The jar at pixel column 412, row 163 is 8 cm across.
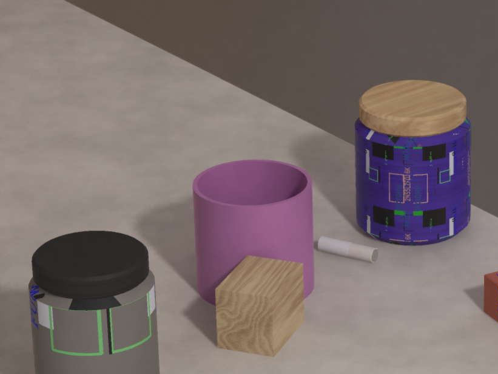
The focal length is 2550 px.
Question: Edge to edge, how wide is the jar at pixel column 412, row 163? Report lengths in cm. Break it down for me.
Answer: Actual span ≈ 8.0 cm (your figure)
Answer: 8.0 cm
